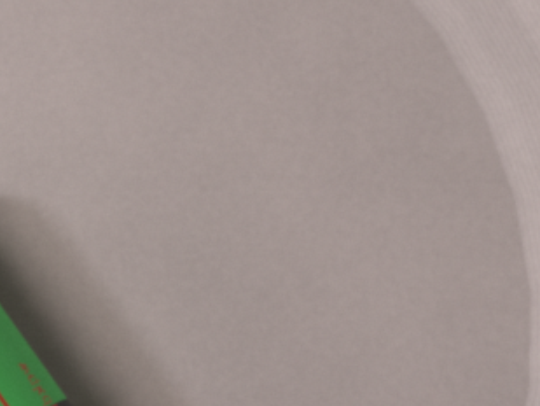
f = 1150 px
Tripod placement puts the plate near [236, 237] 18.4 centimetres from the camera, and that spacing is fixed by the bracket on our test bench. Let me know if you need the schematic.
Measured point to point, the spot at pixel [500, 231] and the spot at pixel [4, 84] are 8.3 centimetres apart.
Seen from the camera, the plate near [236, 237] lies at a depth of 18.4 centimetres.
